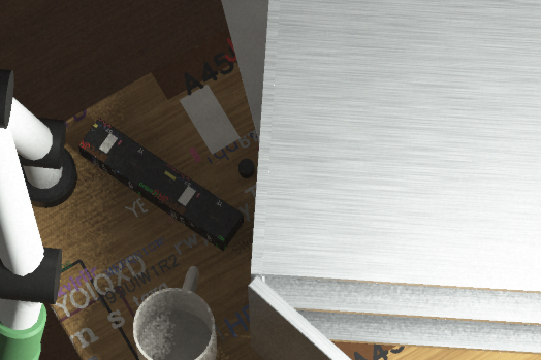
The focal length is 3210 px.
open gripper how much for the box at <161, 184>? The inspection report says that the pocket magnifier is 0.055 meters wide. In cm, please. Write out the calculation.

Distance: about 361.6 cm
Edge pixels: (149, 200), (172, 167)
Apparent size = sqrt((172 - 149)^2 + (200 - 167)^2) = 40 px
Real size = distance * apparent size / focal length = 361.6 * 40 / 3210 = 4.5 cm
